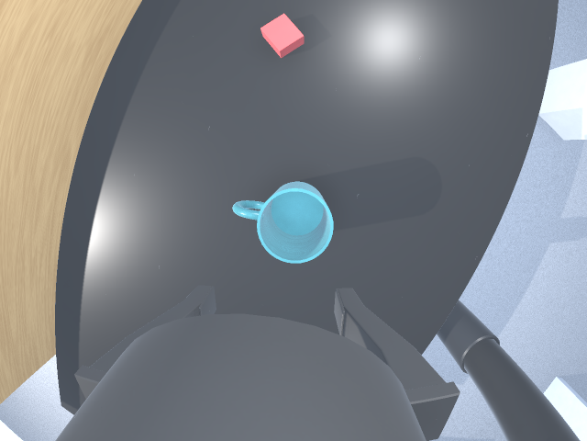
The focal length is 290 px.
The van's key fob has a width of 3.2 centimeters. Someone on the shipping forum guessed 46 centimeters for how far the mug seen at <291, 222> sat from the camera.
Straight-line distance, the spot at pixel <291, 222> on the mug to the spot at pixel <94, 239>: 34 centimeters.
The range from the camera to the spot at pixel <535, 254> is 116 centimeters.
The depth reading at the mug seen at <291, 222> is 40 centimeters.
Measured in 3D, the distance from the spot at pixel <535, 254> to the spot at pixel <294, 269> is 148 centimeters.
